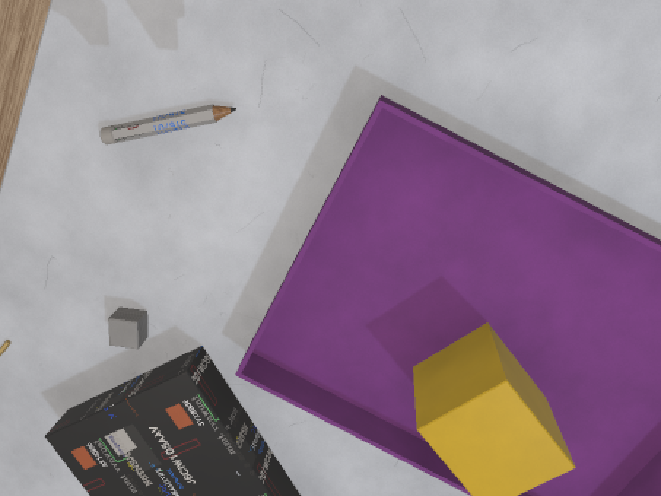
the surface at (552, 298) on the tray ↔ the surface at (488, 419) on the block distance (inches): 3.8
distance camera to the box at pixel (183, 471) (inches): 16.6
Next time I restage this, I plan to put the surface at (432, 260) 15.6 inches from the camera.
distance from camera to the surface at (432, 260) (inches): 15.4
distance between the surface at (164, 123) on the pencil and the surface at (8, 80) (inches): 45
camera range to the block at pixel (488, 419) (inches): 13.3
